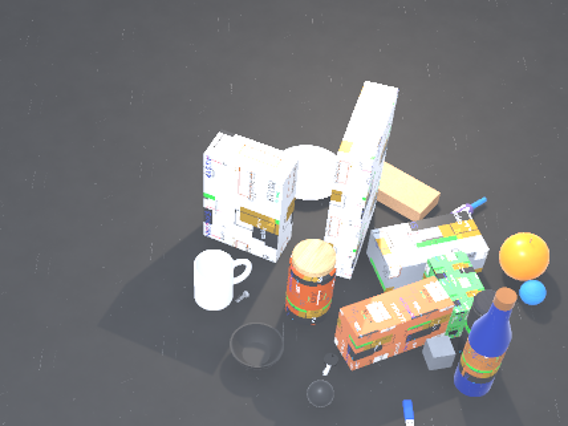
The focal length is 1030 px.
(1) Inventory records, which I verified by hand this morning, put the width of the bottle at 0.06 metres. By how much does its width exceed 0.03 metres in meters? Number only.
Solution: 0.03
